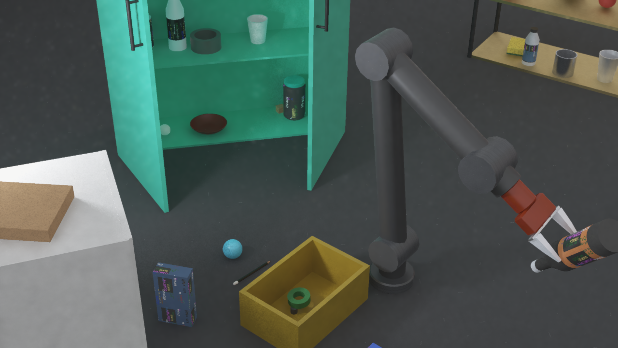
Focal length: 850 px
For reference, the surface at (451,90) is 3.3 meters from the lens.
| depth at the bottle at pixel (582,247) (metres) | 1.9 |
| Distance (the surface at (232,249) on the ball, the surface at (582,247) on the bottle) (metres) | 1 |
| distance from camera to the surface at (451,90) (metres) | 3.3 |
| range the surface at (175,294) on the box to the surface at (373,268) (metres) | 0.6 |
